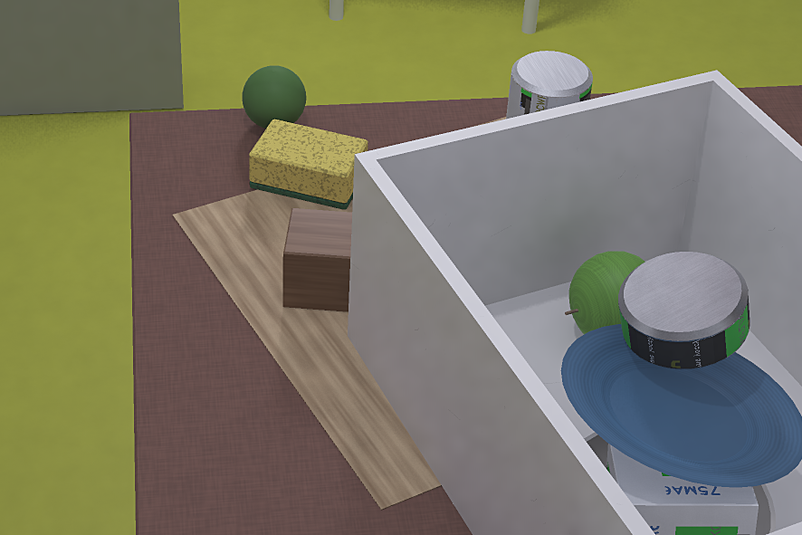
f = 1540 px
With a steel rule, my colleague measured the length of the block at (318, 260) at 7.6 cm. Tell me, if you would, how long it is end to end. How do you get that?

Real size ≈ 7.6 cm (as stated)
Answer: 7.6 cm
